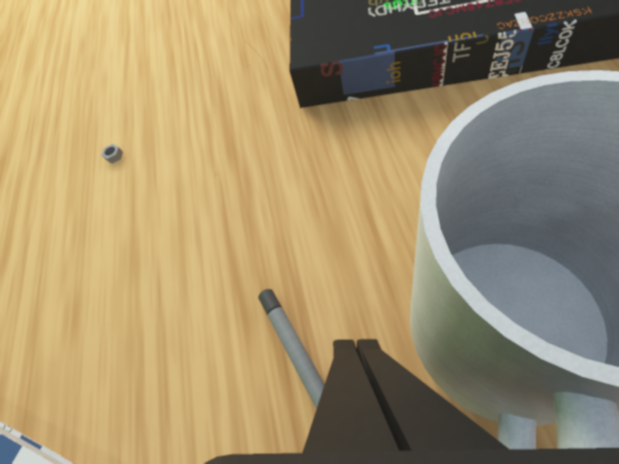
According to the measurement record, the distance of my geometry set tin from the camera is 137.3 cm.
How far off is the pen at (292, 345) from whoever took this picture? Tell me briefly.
It's about 15.8 cm away.
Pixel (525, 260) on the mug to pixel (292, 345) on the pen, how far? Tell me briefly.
About 9.8 cm apart.
